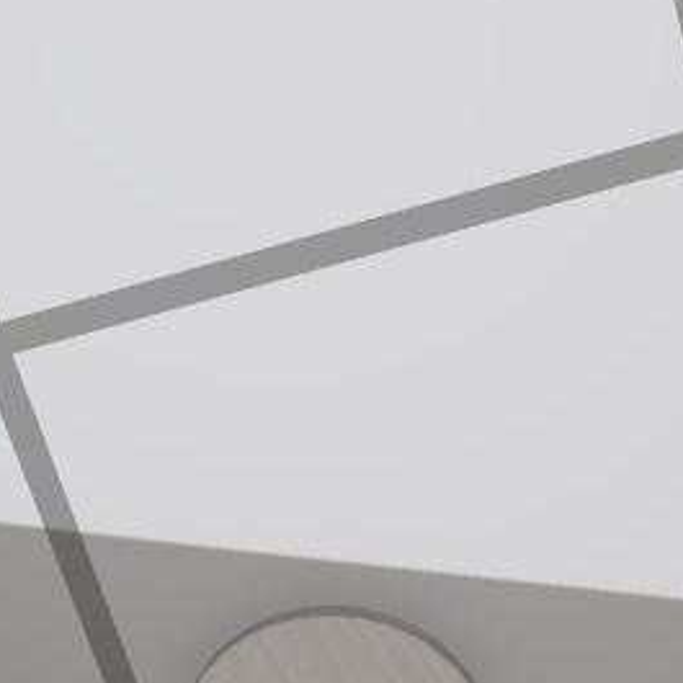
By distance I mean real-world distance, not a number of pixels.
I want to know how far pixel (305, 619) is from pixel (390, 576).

roughly 0.7cm

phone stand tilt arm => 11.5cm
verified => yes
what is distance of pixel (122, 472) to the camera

That's 8.5cm.

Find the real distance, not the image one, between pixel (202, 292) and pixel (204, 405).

Estimated: 0.8cm.

